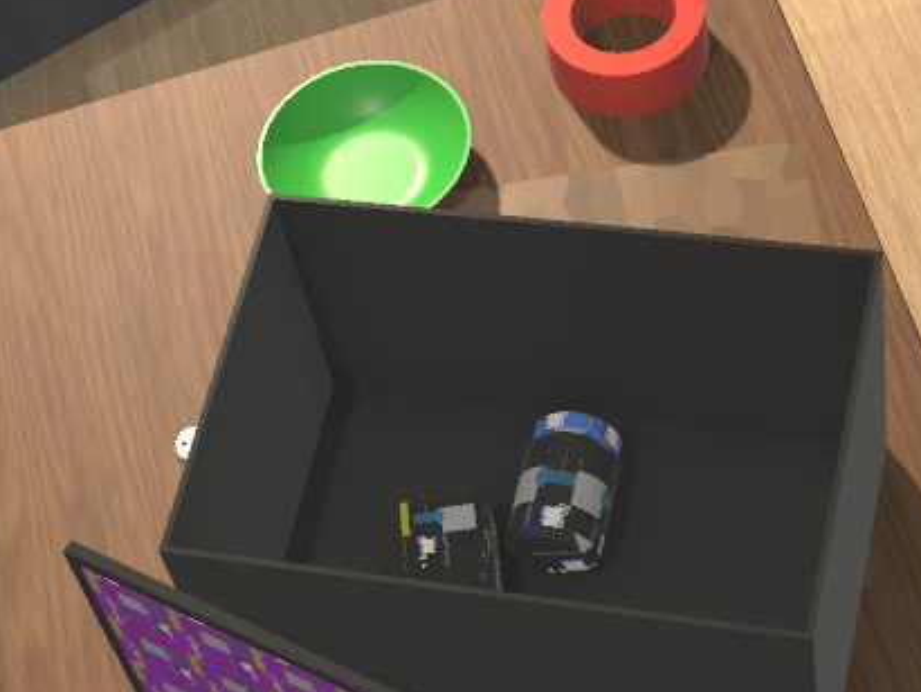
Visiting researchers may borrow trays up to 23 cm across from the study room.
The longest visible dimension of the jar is 11 cm.
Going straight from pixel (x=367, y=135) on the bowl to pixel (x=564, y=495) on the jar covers 38 cm.
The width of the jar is 6 cm.
